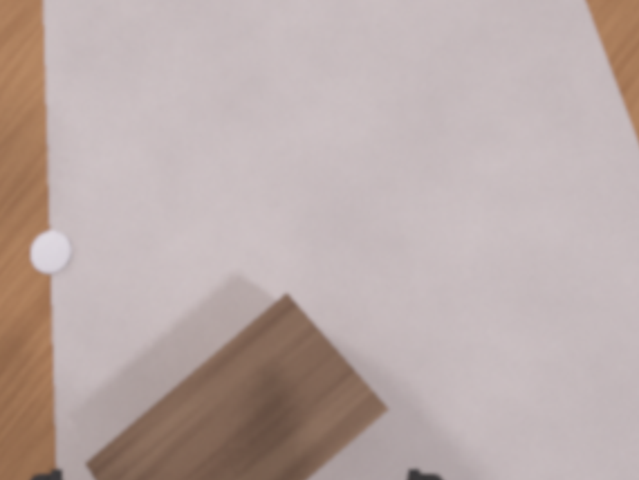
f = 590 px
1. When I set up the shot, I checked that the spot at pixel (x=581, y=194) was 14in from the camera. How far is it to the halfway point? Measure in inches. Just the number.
7
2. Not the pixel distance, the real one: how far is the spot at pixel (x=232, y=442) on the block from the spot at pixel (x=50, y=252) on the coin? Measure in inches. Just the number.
6.6
